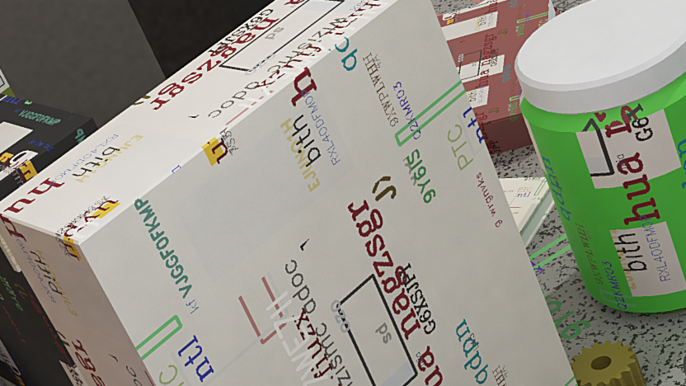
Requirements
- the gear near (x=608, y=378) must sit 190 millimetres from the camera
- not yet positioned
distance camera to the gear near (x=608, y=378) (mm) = 645
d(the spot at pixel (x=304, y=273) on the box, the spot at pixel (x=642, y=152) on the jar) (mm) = 177
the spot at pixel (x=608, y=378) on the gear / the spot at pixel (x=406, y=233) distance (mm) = 130
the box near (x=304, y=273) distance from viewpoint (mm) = 541
